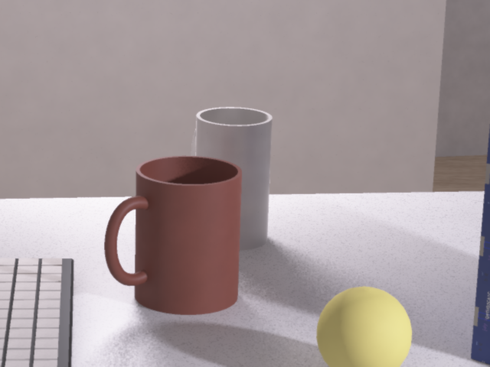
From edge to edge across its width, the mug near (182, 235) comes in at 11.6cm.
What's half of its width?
5.8cm
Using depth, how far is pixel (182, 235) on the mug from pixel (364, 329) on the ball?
~20.6cm
